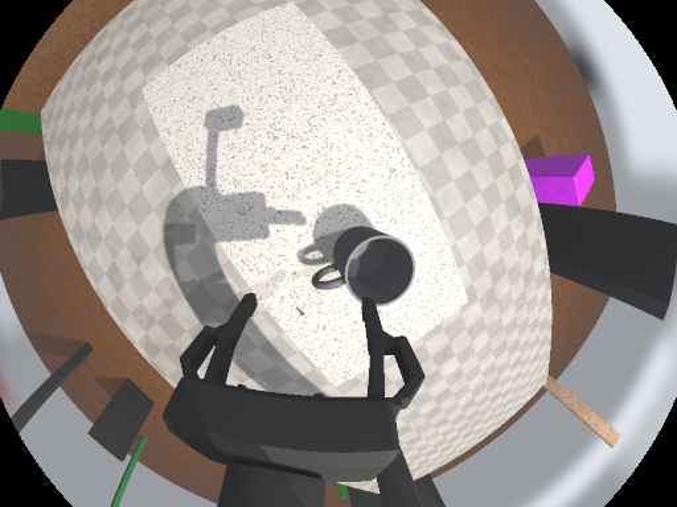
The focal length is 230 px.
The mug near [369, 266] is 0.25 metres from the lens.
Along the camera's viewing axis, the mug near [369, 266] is 0.25 metres out.
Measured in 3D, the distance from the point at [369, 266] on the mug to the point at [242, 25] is 0.346 metres.
